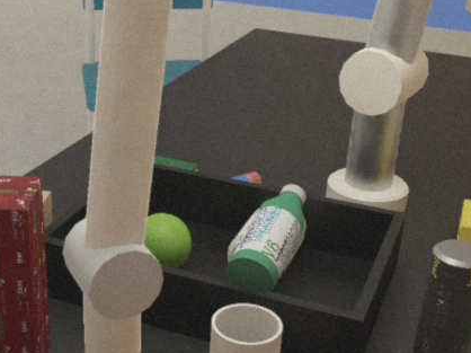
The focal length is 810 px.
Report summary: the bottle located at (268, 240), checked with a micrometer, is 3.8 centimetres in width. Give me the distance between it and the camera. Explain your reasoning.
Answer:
Real size = 3.8 cm (as stated)
Edge pixels: (250, 227), (292, 248)
Apparent size = sqrt((292 - 250)**2 + (248 - 227)**2) = 47 px
Distance = focal length * real size / apparent size = 810 * 3.8 / 47 = 65.5 cm
